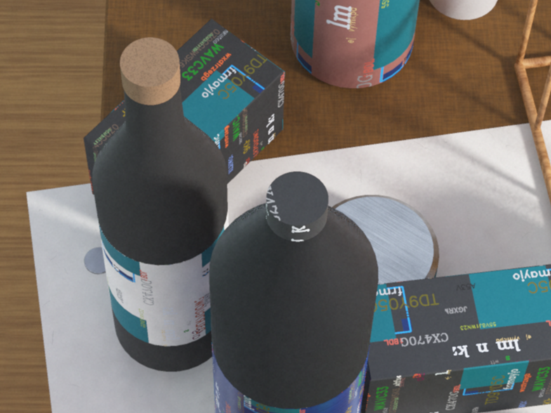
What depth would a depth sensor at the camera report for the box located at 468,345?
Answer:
Roughly 1.078m
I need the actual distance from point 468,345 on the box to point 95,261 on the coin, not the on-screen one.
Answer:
Roughly 0.263m
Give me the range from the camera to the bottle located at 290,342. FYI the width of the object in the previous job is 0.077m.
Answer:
Roughly 0.9m
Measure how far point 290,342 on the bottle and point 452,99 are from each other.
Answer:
Roughly 0.399m
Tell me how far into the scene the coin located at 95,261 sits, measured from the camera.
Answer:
Roughly 1.185m
